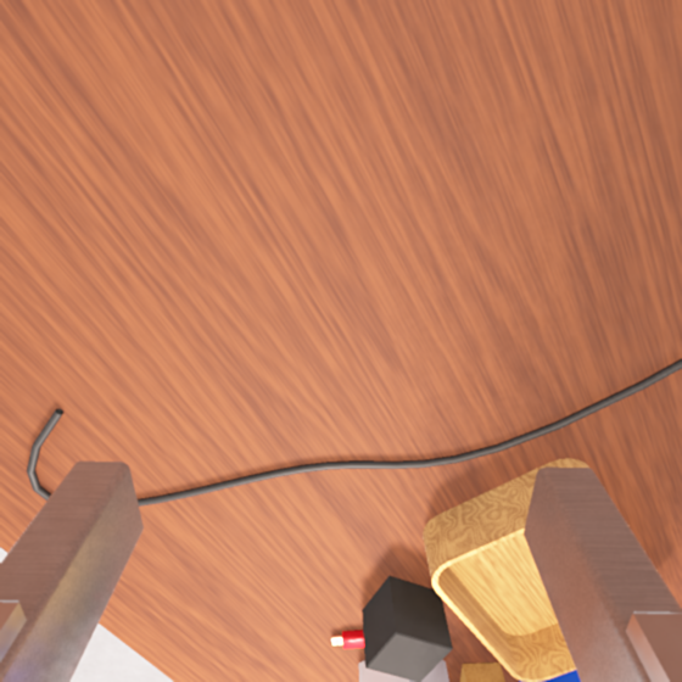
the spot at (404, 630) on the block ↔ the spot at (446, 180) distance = 0.232 metres
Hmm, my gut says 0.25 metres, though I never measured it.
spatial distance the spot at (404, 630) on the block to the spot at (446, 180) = 0.232 metres
